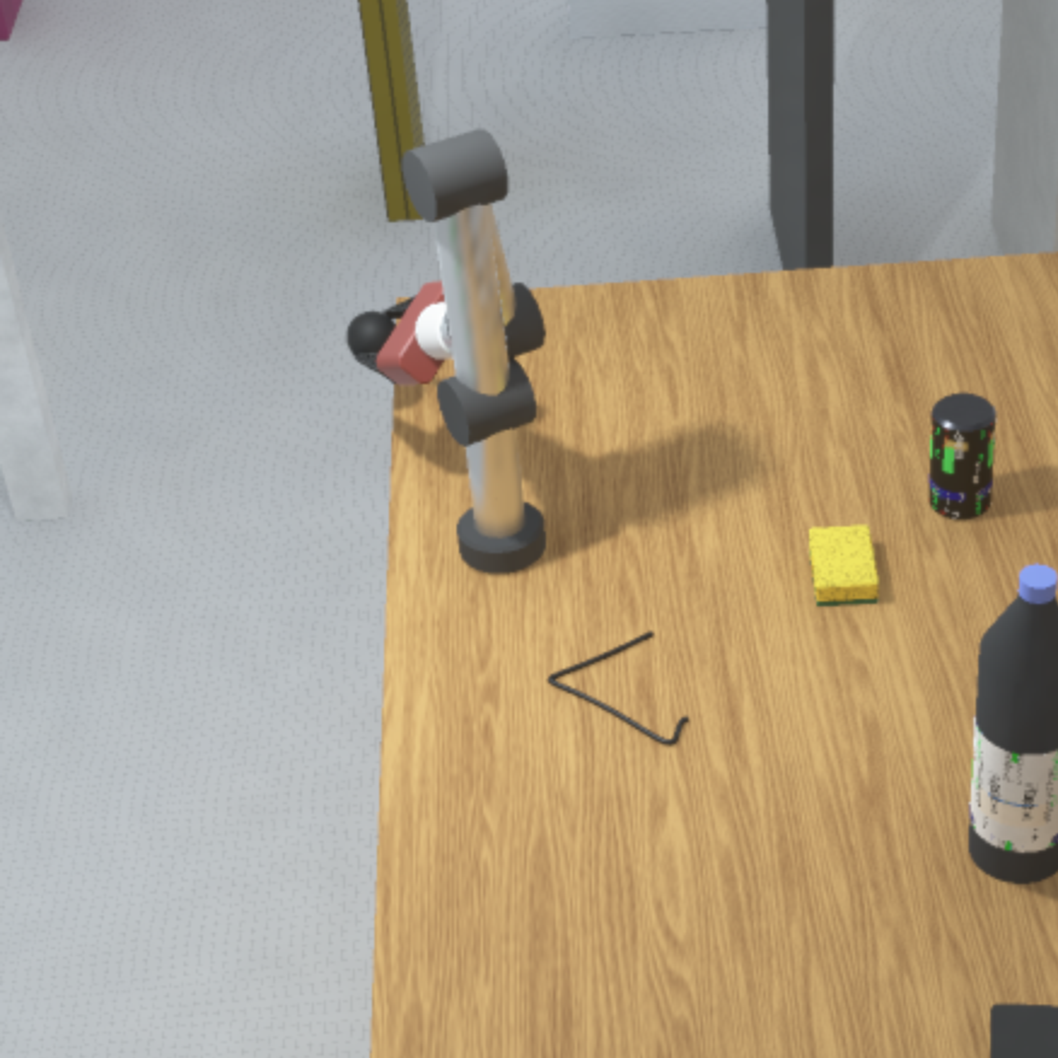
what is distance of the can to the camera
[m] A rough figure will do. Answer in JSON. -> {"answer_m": 2.3}
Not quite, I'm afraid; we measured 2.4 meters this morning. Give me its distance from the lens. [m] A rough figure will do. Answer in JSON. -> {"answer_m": 2.4}
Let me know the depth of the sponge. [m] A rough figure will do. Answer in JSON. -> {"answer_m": 2.4}
